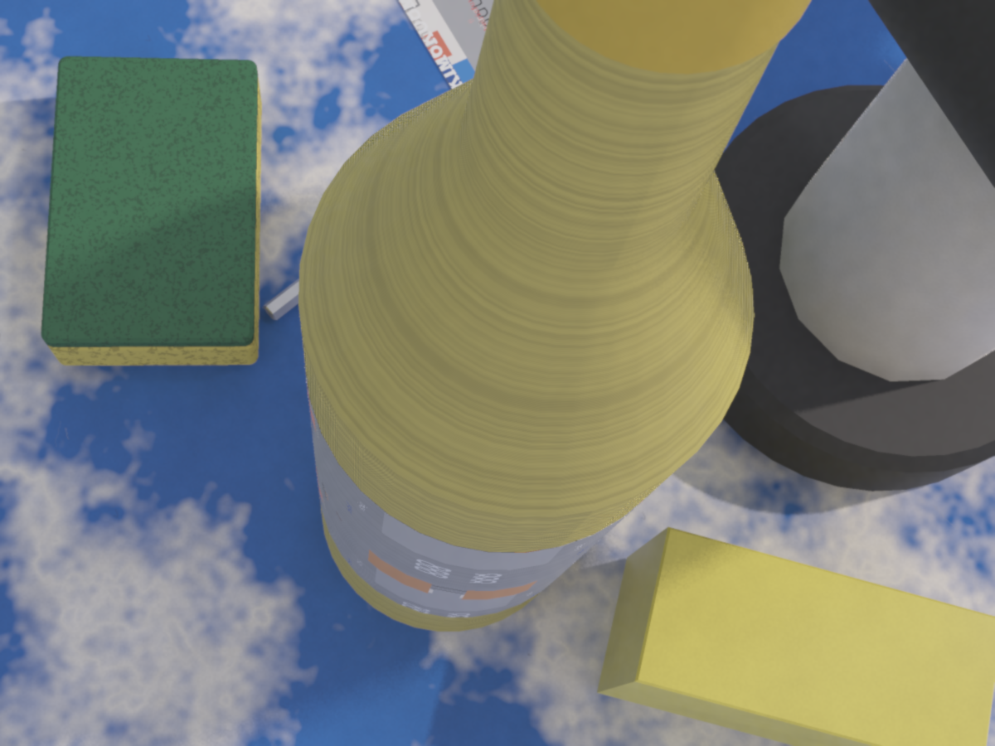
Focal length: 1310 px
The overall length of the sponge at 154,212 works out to 0.094 meters.
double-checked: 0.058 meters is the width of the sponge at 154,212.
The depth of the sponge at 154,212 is 0.369 meters.
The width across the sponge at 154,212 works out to 0.058 meters.
